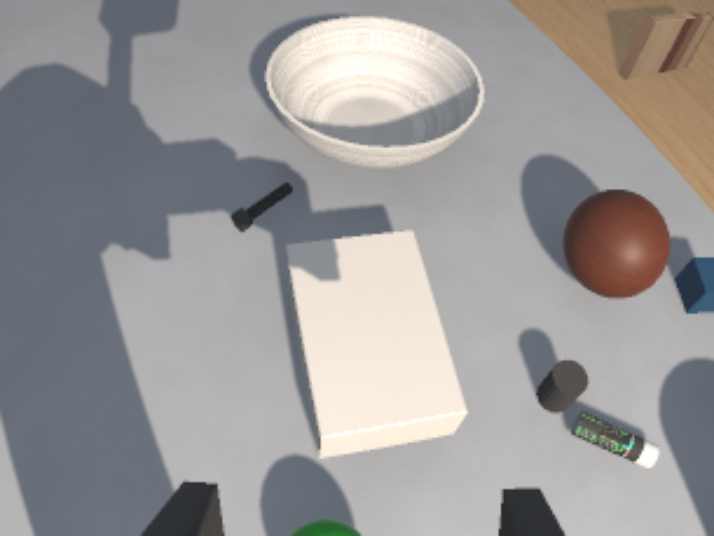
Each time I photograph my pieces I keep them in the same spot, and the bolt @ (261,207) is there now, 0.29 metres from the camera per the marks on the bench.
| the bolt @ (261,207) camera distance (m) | 0.29 |
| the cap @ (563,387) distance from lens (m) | 0.233 |
